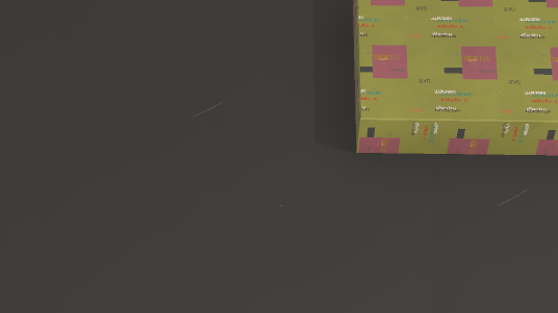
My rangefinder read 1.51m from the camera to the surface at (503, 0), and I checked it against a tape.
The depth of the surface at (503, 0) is 1.51m.
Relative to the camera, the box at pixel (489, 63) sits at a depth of 1.48m.
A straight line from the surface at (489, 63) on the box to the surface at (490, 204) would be 0.1m long.
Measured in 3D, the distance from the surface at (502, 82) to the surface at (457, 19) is 0.06m.
